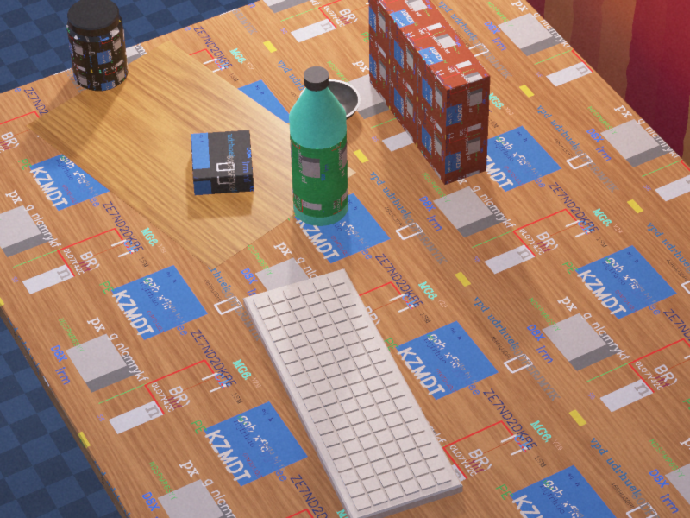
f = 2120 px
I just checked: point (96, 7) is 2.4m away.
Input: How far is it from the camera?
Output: 2.4m
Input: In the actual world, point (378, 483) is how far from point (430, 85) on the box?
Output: about 0.47m
